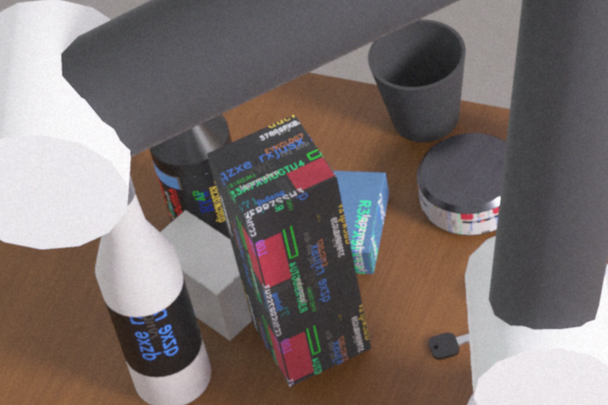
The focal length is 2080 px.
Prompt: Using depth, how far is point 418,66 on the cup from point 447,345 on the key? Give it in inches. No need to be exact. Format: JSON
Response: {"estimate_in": 11}

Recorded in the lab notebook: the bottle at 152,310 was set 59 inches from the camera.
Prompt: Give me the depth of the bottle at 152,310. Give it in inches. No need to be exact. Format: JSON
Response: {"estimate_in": 59}

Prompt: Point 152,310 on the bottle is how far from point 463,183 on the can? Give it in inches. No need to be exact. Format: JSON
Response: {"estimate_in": 12}

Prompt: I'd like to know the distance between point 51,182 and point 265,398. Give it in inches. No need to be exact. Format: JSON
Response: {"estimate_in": 19}

